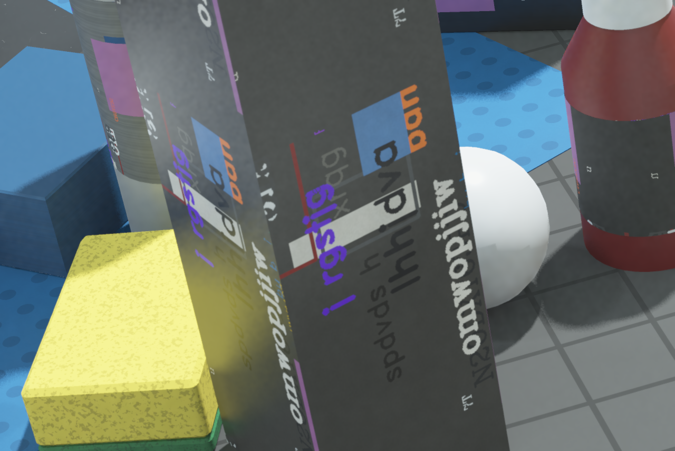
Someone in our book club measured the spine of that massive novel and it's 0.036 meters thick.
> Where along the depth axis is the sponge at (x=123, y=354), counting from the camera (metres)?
~0.724 meters
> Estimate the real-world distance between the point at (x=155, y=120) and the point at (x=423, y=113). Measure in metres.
~0.083 meters
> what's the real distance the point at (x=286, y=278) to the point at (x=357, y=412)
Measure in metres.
~0.057 meters
